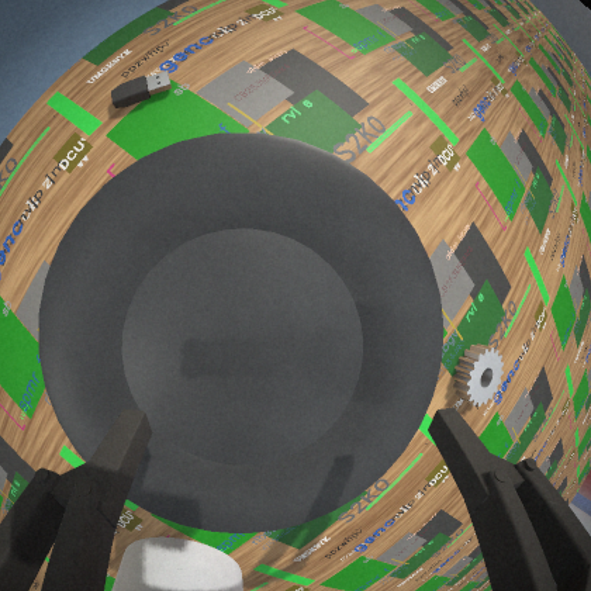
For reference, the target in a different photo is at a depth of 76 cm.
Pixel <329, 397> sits 12.9 cm from the camera.
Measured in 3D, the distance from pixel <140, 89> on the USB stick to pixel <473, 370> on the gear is 23.8 cm.
